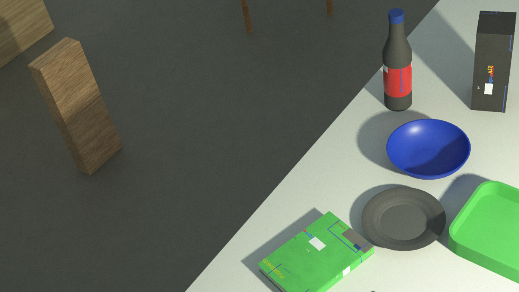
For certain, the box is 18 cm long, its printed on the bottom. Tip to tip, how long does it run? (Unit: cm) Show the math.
Actual size ≈ 18.0 cm (from the question)
There's nothing to calculate: the length is 18.0 cm.
